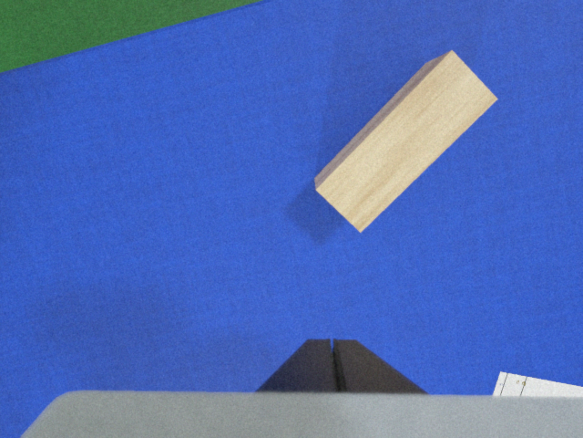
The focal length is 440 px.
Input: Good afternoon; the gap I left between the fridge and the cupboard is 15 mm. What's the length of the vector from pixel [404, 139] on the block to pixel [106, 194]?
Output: around 154 mm
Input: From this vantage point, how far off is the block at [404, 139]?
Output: around 181 mm
